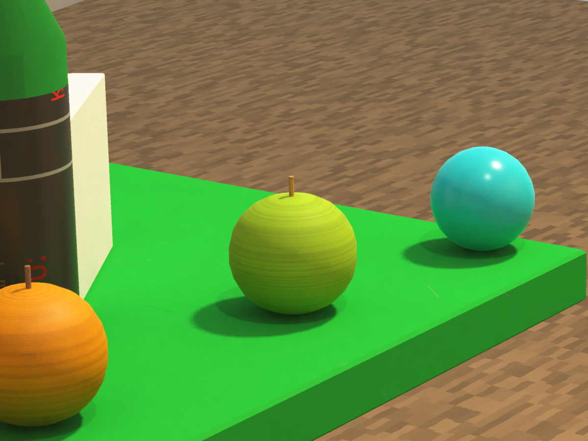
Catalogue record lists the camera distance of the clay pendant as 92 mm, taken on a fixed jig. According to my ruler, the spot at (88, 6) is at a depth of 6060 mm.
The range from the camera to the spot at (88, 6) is 6060 mm.
